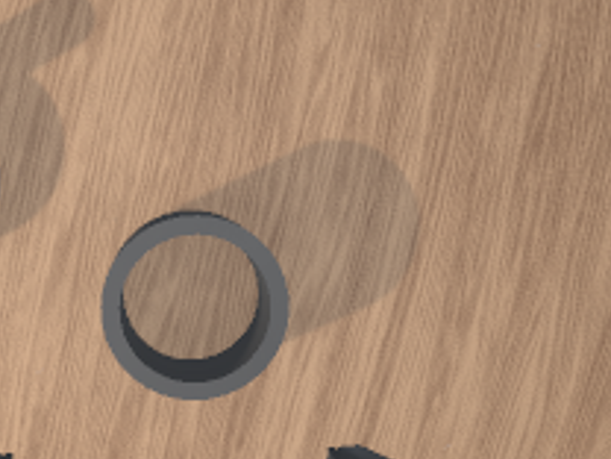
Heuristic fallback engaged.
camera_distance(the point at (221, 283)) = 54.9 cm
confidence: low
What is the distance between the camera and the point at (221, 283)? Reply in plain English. The point at (221, 283) sits about 42.3 cm away.
